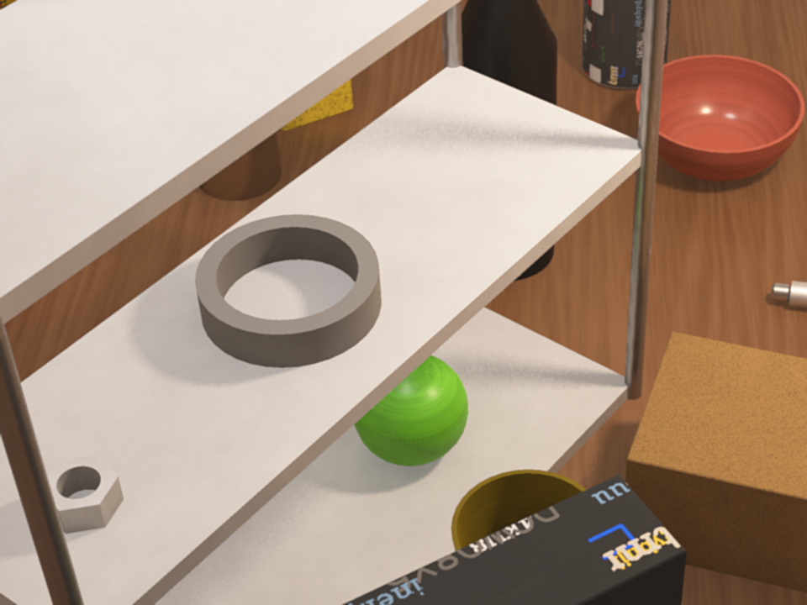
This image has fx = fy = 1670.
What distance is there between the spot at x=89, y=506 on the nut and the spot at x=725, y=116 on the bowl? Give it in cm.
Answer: 75.5 cm.
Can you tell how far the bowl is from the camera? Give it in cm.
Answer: 139.1 cm.
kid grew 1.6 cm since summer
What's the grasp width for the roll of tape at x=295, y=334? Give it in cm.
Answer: 9.6 cm.
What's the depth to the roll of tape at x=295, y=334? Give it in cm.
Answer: 85.9 cm.
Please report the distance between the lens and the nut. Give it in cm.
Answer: 78.1 cm.
